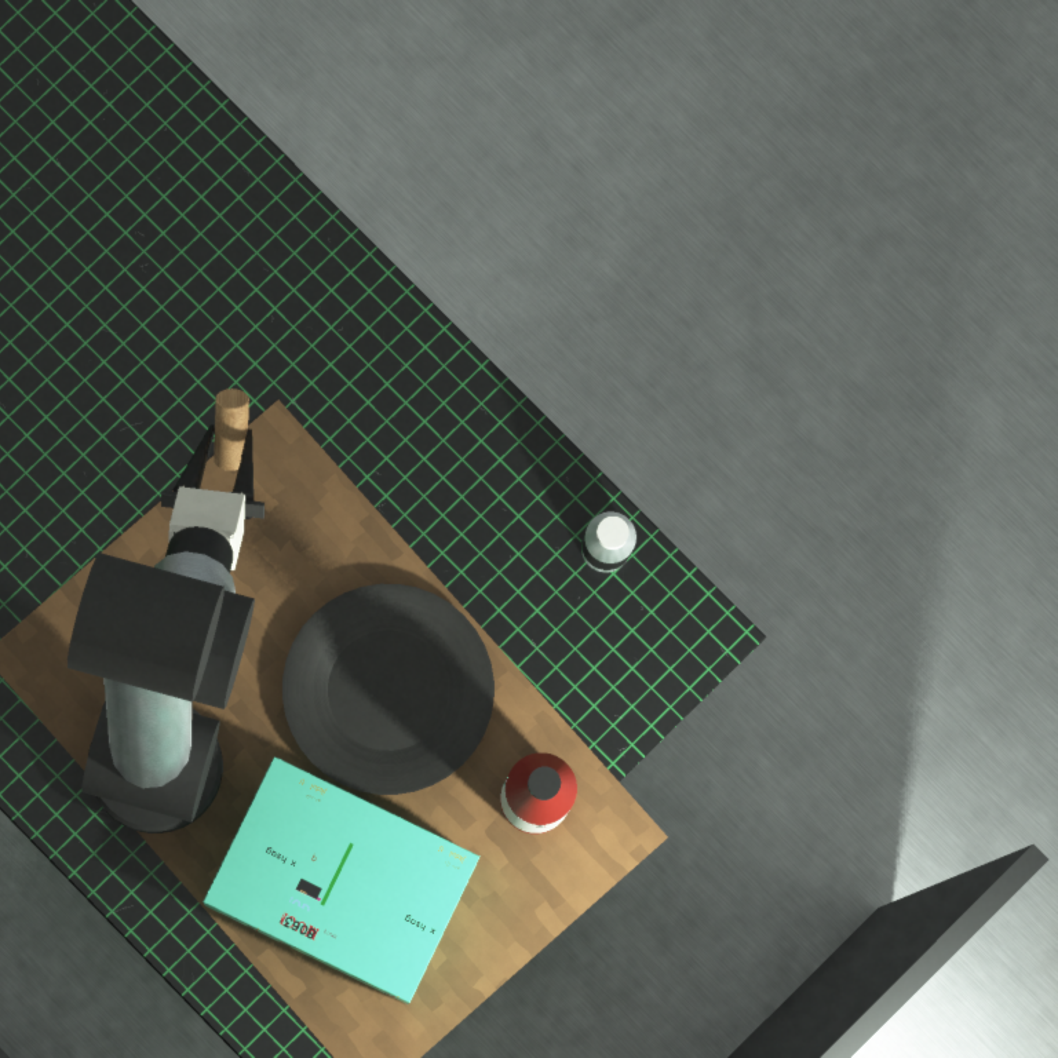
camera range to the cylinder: 3.7 m
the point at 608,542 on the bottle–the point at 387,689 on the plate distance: 0.26 m
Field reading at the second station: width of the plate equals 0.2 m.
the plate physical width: 0.2 m
